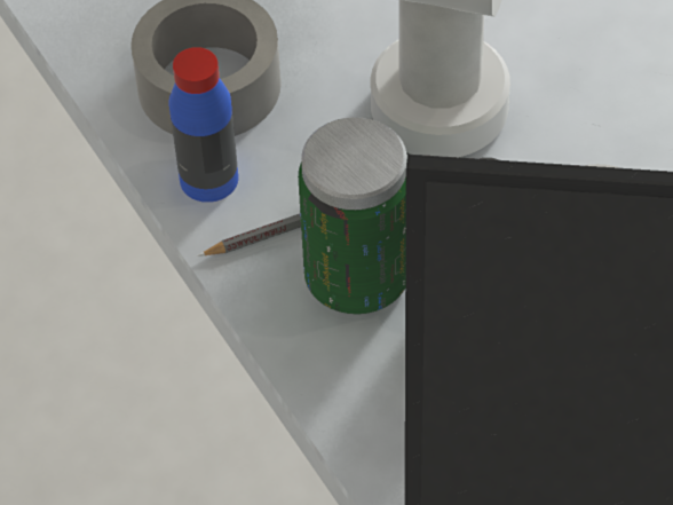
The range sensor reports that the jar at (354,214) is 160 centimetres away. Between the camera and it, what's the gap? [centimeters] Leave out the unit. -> 160
